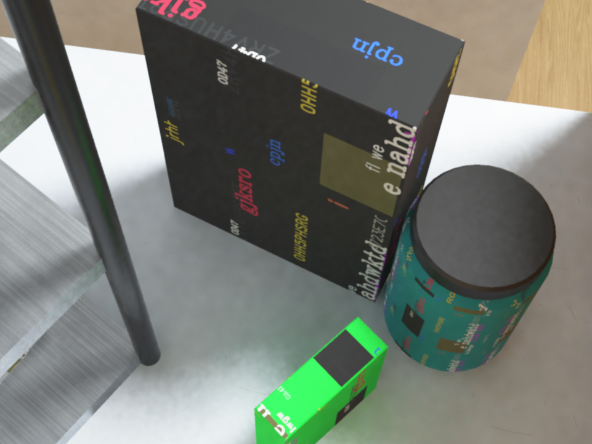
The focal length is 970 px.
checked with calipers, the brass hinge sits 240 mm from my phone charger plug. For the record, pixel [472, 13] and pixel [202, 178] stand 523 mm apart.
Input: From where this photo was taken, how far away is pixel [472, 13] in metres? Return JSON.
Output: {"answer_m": 0.926}
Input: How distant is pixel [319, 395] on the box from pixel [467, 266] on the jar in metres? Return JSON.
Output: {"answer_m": 0.085}
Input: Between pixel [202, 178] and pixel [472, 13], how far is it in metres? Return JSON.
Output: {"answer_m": 0.523}
